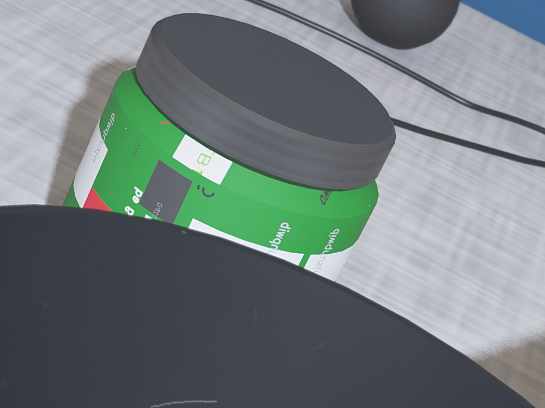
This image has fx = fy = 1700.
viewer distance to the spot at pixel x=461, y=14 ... 1004mm
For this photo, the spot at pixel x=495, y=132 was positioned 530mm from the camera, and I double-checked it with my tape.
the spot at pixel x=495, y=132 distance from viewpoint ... 530mm
